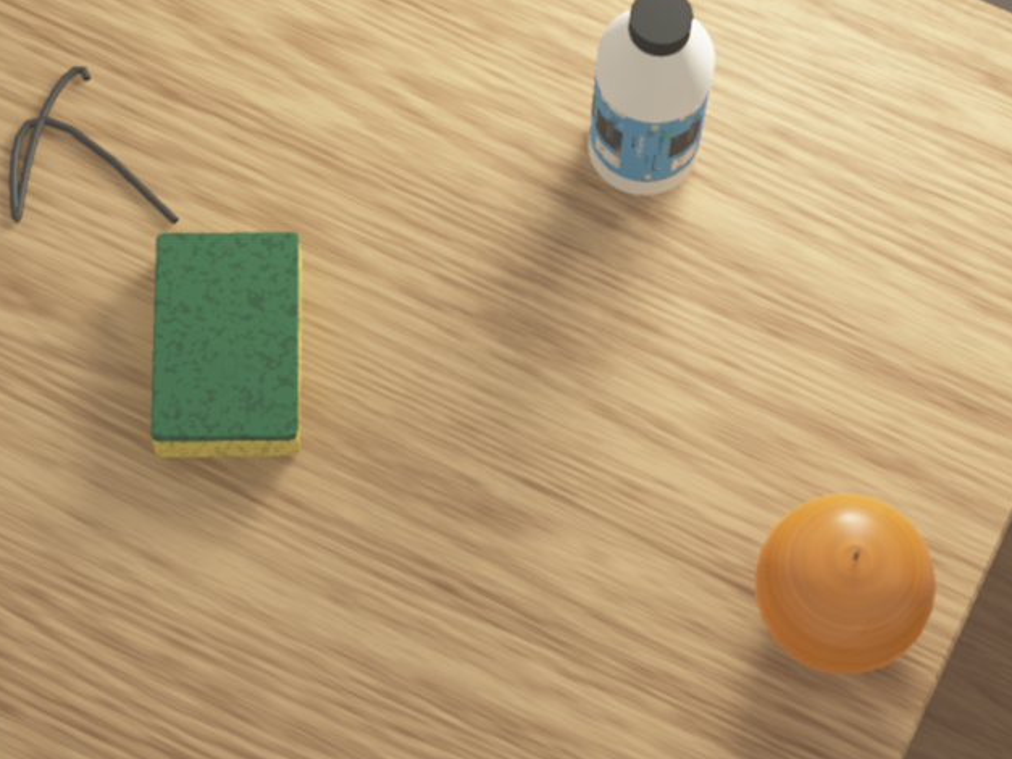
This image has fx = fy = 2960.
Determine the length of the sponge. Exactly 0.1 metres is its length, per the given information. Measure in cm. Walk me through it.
Actual size ~ 10.0 cm (your figure)
There's nothing to calculate: the length is 10.0 cm.
